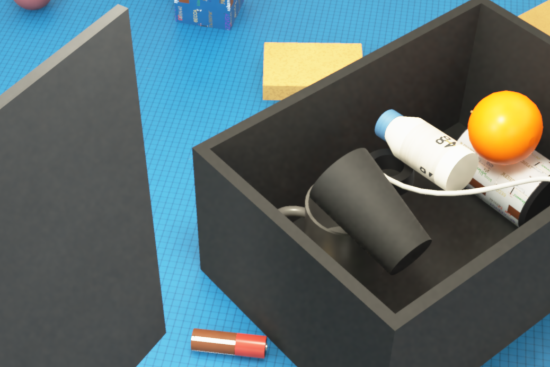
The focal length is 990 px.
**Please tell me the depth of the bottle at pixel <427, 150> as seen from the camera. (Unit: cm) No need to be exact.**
Approximately 92 centimeters.

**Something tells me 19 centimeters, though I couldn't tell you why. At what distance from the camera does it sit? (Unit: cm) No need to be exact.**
Approximately 92 centimeters.

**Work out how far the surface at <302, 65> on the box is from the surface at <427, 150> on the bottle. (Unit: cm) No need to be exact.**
Approximately 33 centimeters.

